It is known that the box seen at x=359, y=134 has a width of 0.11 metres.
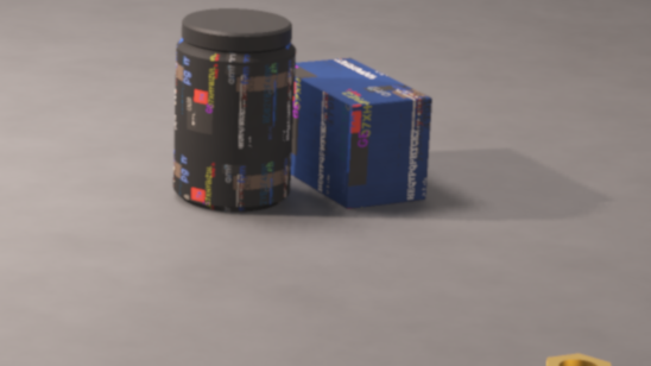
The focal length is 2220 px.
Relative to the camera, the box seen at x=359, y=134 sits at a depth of 1.64 metres.
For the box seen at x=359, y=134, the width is 0.11 metres.
